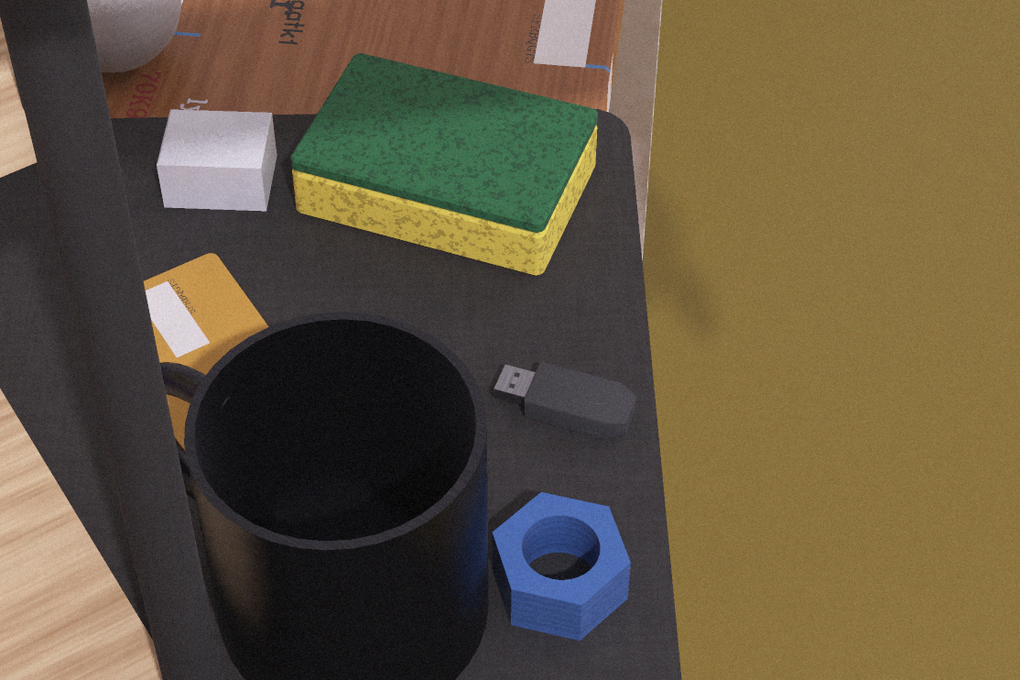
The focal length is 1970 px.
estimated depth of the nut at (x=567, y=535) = 24.9 inches
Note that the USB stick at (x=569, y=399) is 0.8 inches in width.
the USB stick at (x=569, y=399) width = 0.8 inches
